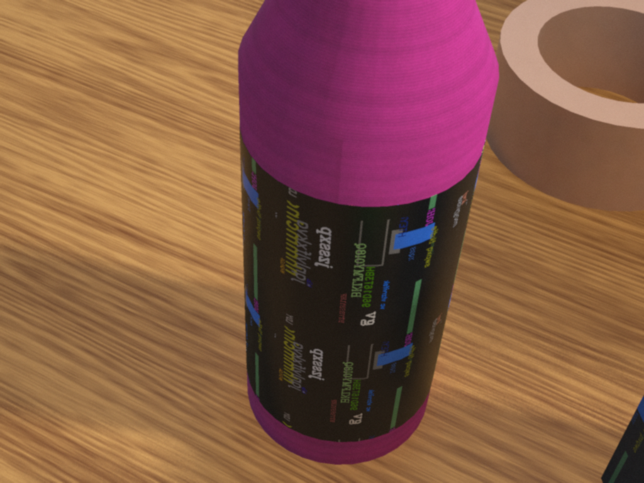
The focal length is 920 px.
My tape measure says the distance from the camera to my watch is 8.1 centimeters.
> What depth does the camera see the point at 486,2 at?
Roughly 53.5 centimeters from the viewpoint.
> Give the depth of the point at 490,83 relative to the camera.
Estimated at 23 centimeters.
